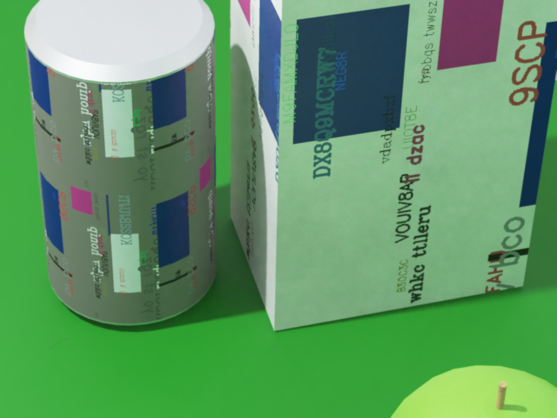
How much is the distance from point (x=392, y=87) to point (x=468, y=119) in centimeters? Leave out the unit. 3.5
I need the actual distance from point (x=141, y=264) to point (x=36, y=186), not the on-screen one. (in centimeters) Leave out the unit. 10.5
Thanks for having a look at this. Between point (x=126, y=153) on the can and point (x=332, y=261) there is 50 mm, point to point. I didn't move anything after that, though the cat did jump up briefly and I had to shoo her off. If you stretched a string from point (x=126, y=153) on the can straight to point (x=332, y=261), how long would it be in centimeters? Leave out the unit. 5
